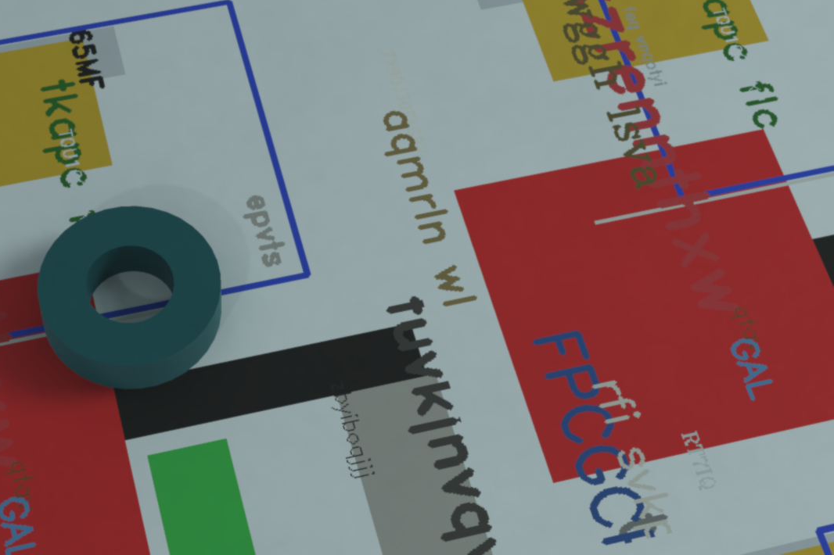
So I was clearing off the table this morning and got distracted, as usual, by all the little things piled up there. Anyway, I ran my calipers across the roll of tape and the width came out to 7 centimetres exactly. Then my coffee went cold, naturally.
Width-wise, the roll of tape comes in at 7 centimetres.
